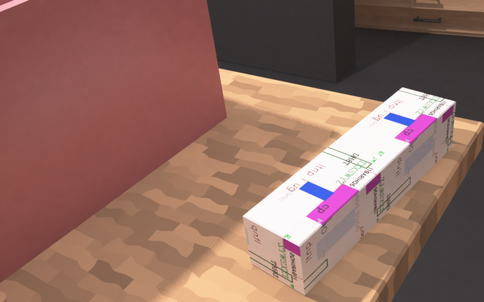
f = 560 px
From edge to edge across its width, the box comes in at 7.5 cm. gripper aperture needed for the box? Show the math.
Actual size ≈ 7.5 cm (as stated)
There's nothing to calculate: the width is 7.5 cm.
